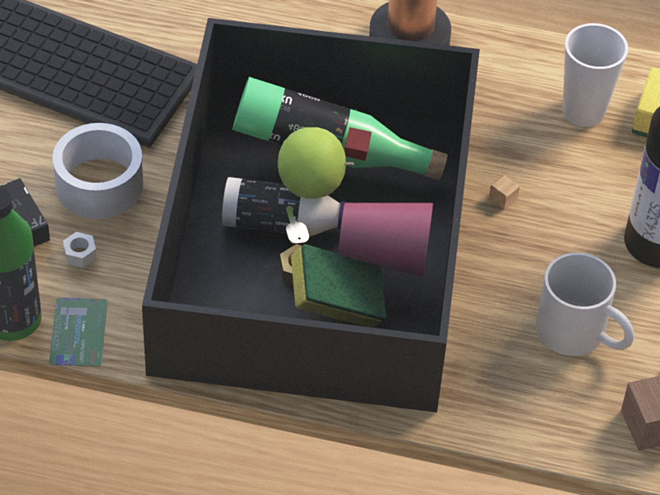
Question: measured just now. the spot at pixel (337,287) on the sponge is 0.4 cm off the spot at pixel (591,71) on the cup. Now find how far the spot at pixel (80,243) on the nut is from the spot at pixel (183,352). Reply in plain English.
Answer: My estimate is 0.2 m.

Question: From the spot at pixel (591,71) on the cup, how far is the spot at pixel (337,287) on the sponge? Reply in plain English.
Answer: Roughly 0.4 m. The 0.4 cm figure must have the wrong number or unit.

